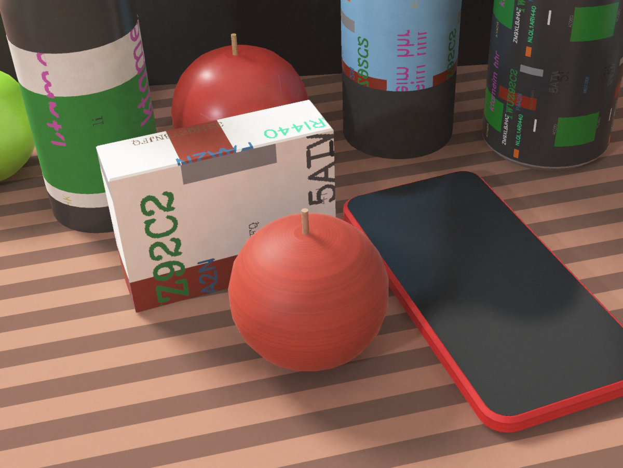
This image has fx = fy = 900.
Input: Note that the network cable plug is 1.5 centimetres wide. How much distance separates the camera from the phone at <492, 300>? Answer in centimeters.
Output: Around 36.8 centimetres.
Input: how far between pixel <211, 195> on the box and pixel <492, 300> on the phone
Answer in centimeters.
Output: Around 12.3 centimetres.
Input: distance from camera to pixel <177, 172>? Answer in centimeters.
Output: Around 34.9 centimetres.
